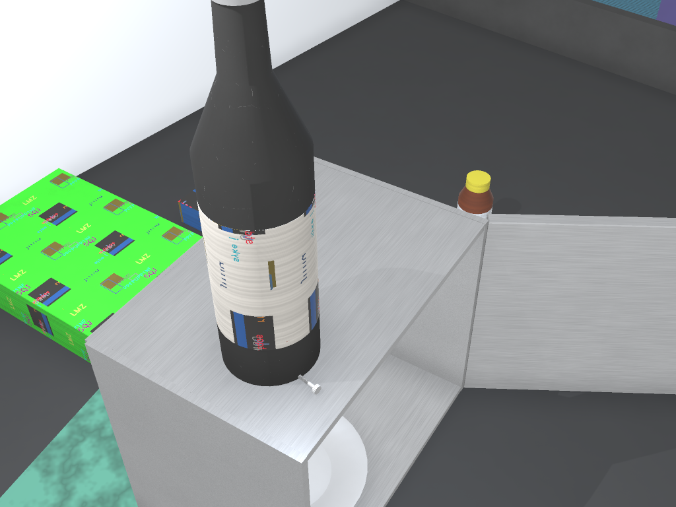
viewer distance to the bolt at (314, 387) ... 583 millimetres.
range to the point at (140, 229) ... 1012 millimetres.
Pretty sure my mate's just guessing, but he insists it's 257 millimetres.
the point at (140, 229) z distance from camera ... 1012 millimetres.
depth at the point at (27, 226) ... 1019 millimetres.
